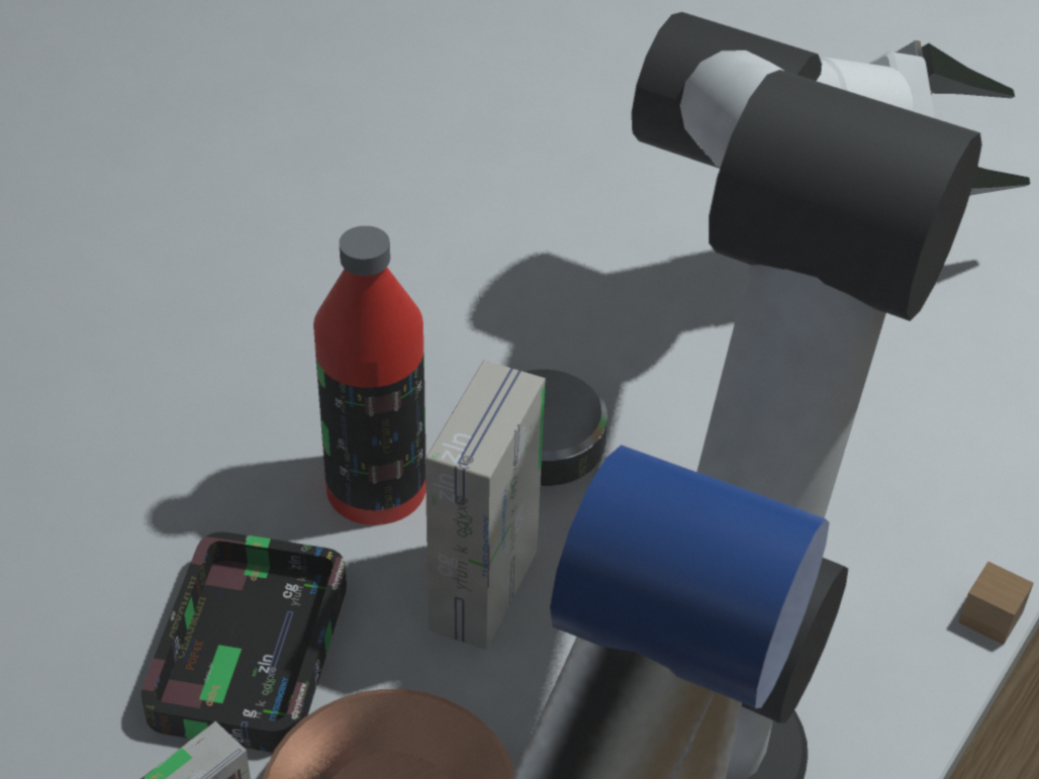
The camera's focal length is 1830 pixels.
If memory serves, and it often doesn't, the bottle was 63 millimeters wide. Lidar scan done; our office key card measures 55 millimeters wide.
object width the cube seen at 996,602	33 millimeters
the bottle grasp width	65 millimeters
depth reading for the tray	1137 millimeters
